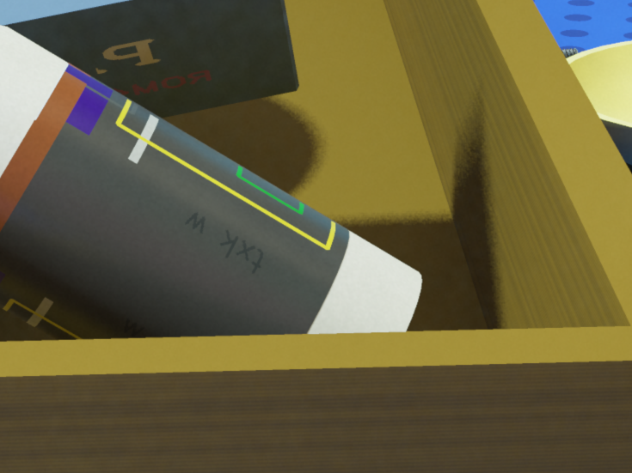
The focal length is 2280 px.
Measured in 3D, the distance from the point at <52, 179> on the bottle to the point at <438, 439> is 8 cm.
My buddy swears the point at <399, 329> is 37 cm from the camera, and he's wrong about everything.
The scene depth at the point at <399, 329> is 39 cm.
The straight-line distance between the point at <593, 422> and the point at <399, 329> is 5 cm.
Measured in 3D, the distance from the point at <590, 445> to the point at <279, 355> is 5 cm.
